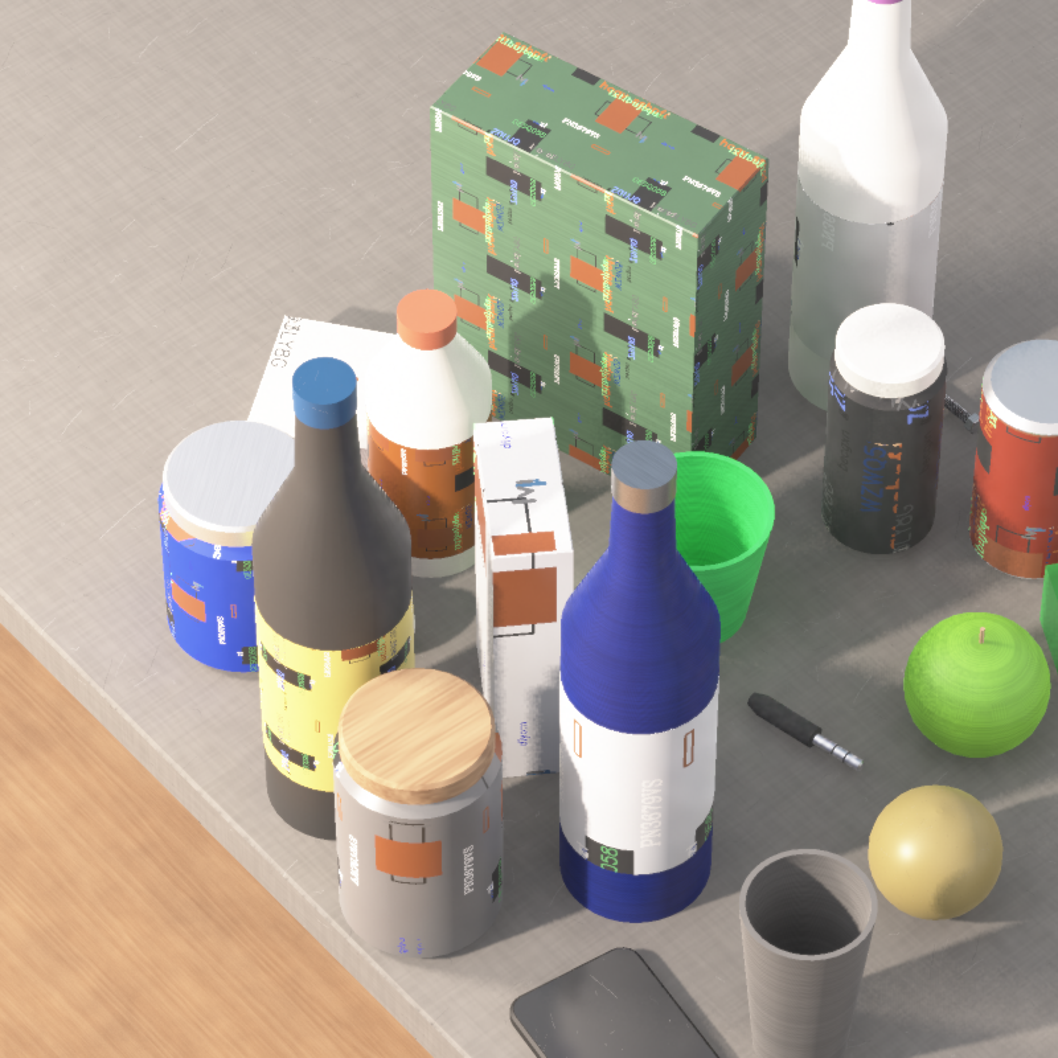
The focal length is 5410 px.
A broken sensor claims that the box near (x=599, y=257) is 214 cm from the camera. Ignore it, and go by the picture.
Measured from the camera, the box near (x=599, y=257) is 275 cm away.
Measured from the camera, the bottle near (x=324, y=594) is 256 cm away.
